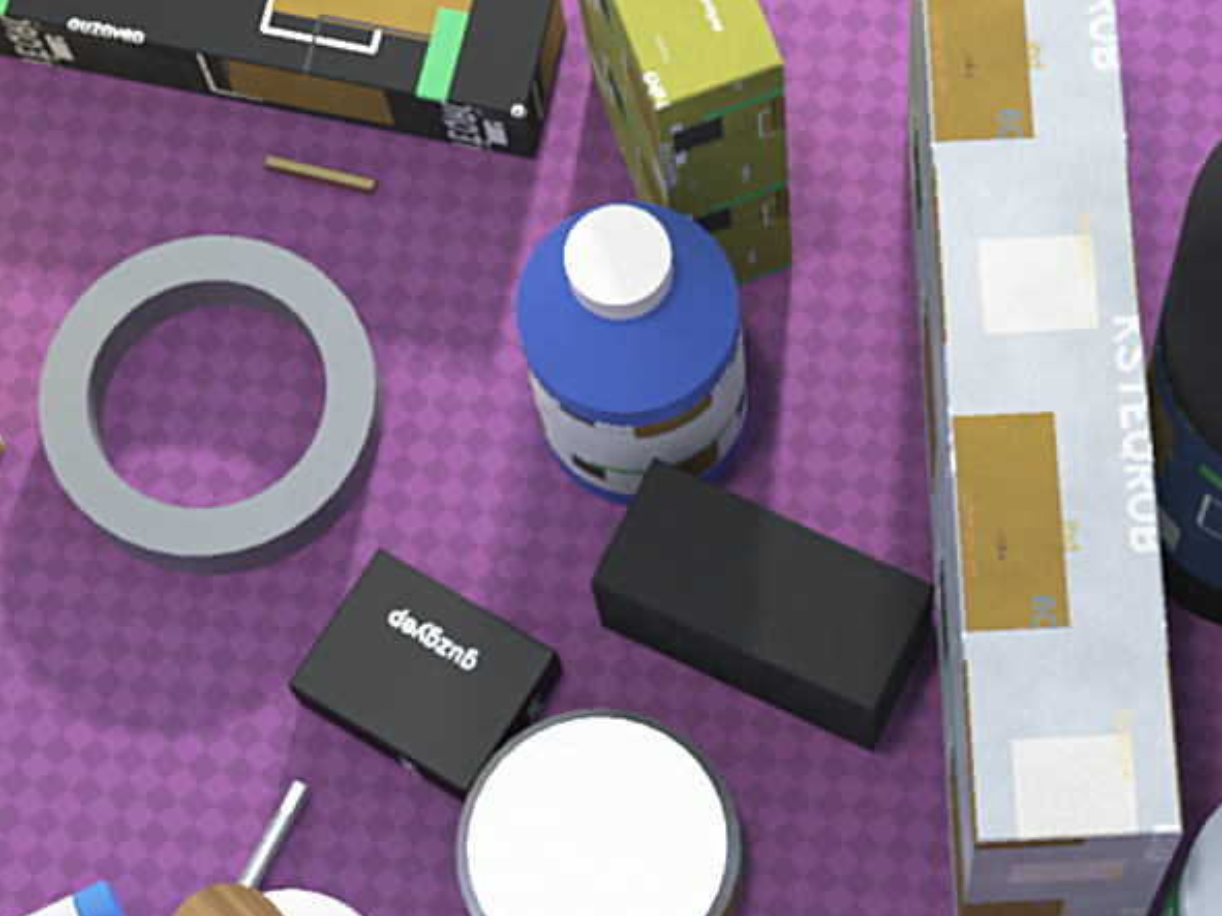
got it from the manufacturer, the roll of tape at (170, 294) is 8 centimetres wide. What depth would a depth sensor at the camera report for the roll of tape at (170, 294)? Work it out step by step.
Real span = 8.0 cm (as stated)
Opposite edges: (60, 481), (363, 330)
Span in the image = √((363 - 60)² + (481 - 330)²) = 339 px
Focal length ≈ 3570 px
Depth = focal length · real span / span in the image = 3570 · 8.0 / 339 = 84.2 cm
